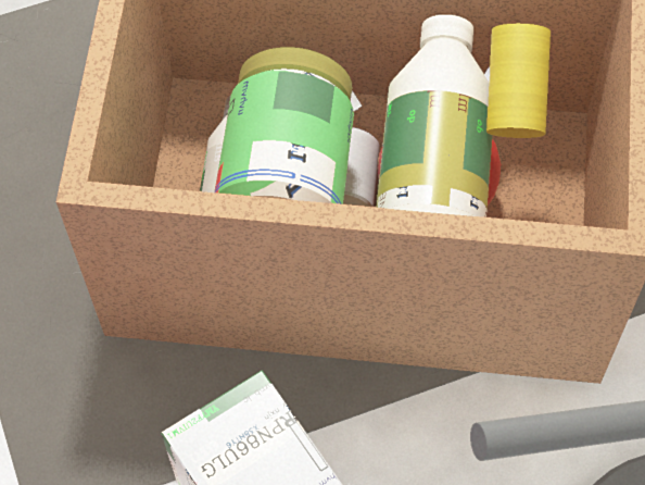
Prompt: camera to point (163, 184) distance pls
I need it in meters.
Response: 0.933 m

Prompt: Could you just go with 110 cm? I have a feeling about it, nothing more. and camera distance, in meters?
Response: 0.933 m

